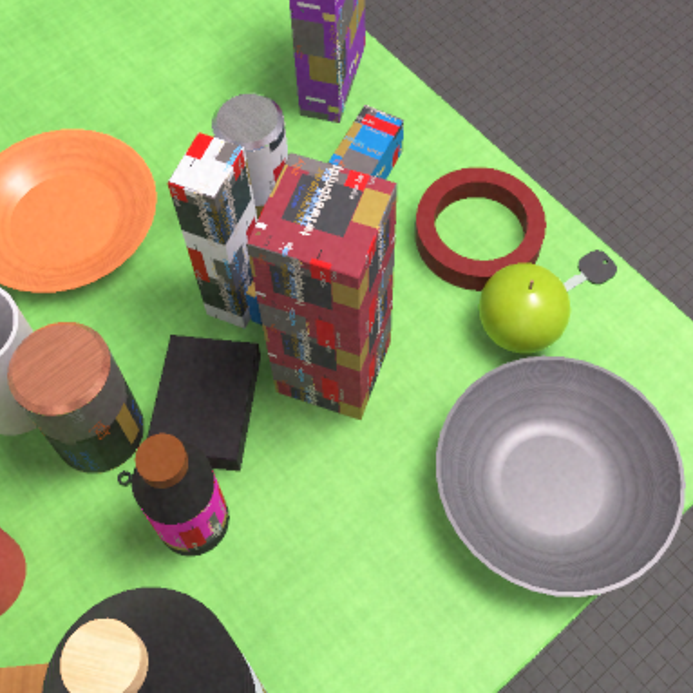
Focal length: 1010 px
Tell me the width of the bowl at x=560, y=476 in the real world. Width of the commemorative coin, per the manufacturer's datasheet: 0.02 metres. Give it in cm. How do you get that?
Distance from the camera: about 70.0 cm
Opposite edges: (436, 476), (683, 476)
Size in the image = 683 - 436 = 247 px
Actual size = distance from the camera * size in the image / focal length = 70.0 * 247 / 1010 = 17.1 cm
